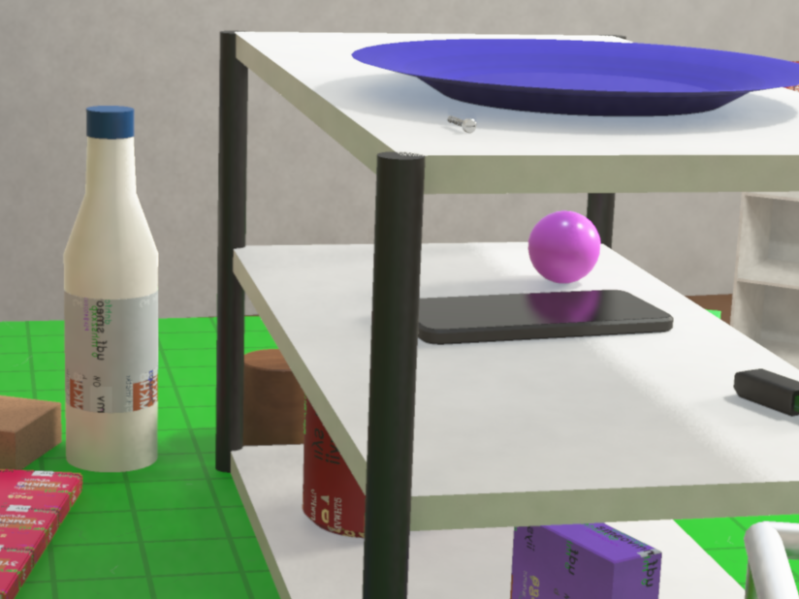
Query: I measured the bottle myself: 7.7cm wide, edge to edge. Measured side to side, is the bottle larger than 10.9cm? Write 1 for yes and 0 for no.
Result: 0
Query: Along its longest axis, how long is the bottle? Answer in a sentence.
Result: The overall length of the bottle works out to 30.7cm.
